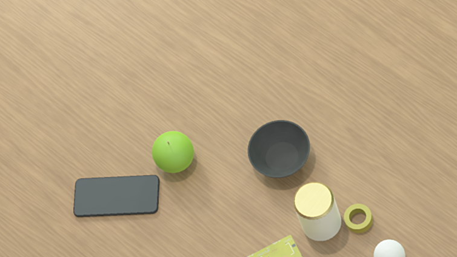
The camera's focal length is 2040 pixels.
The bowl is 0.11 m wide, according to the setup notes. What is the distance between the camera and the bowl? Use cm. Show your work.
Physical span = 11.0 cm, as given
Edges: (248, 149), (309, 149)
Span in the image = 309 - 248 = 61 px
Distance from the camera = focal length * physical span / span in the image = 2040 * 11.0 / 61 = 367.9 cm
